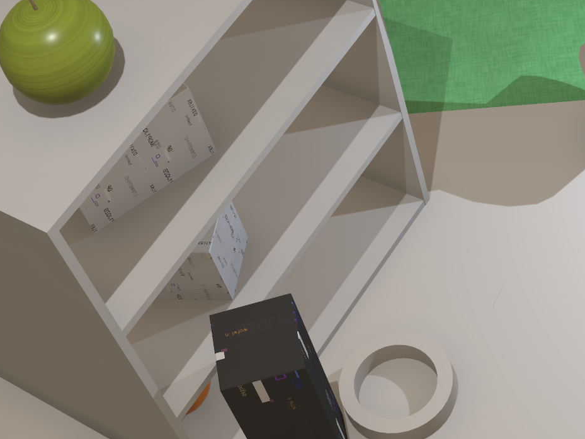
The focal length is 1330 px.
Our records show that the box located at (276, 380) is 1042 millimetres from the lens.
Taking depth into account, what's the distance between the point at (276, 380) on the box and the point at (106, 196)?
Straight line: 197 millimetres.

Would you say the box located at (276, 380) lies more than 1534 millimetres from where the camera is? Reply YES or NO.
NO

